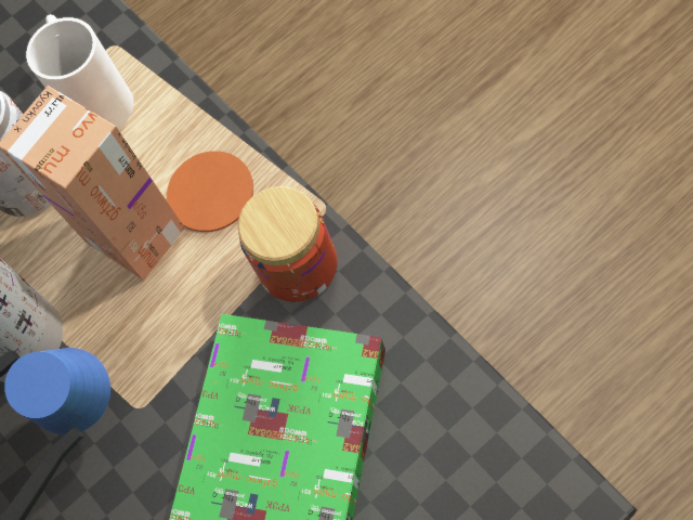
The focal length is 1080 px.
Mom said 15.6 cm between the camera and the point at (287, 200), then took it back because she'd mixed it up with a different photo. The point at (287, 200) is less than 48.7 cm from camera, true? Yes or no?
No
